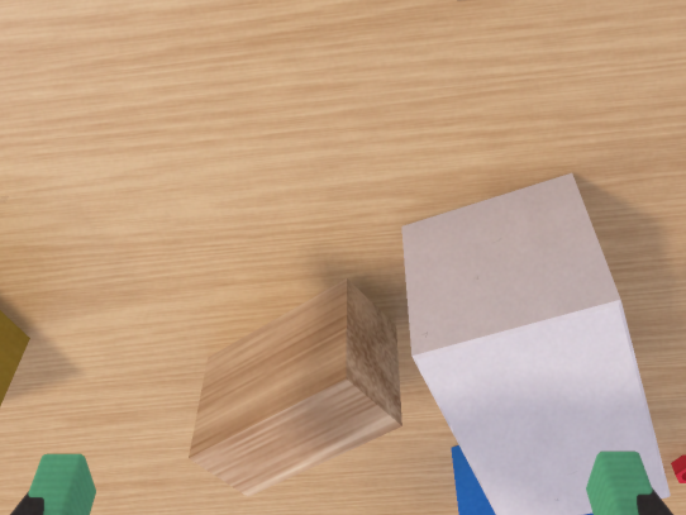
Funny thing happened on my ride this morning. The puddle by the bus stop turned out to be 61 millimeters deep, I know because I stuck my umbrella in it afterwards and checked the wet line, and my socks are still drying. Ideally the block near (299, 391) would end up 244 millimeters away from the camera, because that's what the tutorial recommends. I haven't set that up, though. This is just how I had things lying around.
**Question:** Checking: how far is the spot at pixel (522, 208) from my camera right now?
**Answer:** about 182 millimeters

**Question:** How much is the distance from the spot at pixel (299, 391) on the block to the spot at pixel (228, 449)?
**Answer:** about 27 millimeters

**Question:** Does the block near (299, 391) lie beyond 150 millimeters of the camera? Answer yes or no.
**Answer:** yes

